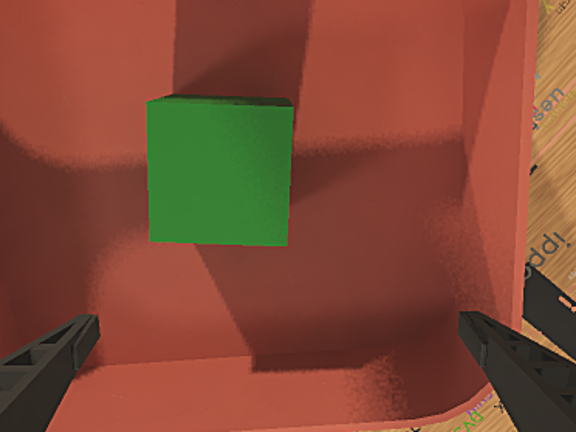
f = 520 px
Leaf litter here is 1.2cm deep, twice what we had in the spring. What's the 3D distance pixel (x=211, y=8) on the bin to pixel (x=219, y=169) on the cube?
8.7cm

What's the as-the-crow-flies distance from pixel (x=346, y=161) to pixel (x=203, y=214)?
8.7cm

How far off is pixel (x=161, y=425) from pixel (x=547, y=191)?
22.3cm

